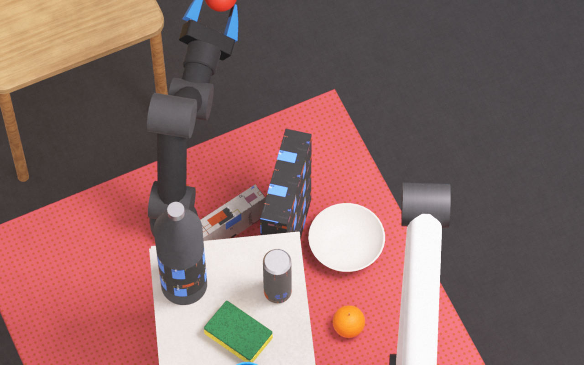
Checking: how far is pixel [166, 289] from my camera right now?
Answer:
413 centimetres
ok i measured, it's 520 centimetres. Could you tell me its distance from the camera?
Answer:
520 centimetres
